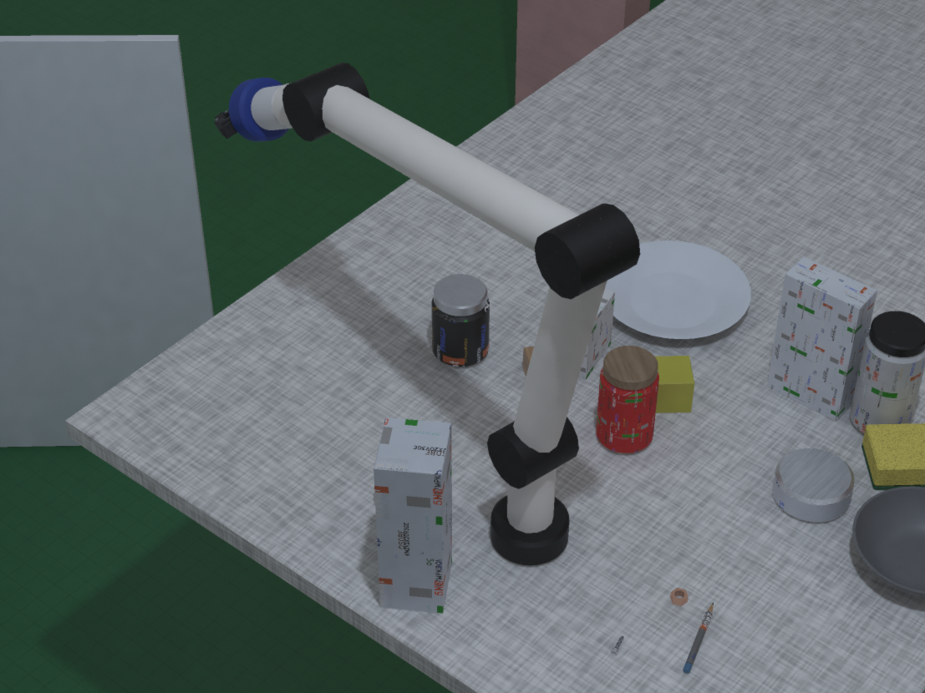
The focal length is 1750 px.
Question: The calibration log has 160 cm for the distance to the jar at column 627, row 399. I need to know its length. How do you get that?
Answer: Distance = 160.0 cm (from the question)
Edges: (622, 452), (632, 345)
Span in the image = √((632 - 622)² + (452 - 345)²) = 107 px
Actual span = distance · span in the image / focal length = 160.0 · 107 / 1750 = 9.8 cm
